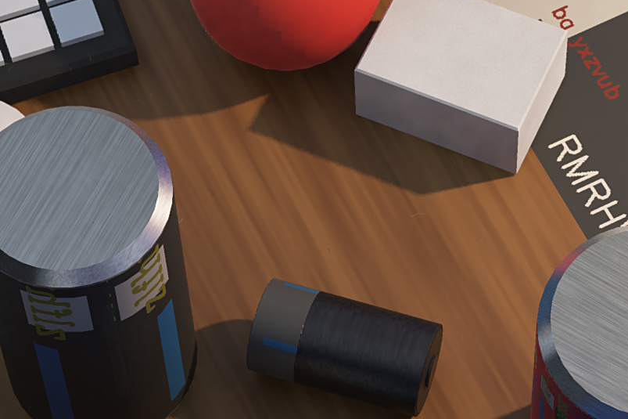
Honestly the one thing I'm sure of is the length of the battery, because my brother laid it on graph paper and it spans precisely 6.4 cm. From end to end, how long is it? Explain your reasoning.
True size = 6.4 cm (your figure)
No estimate is needed, so the answer is 6.4 cm.
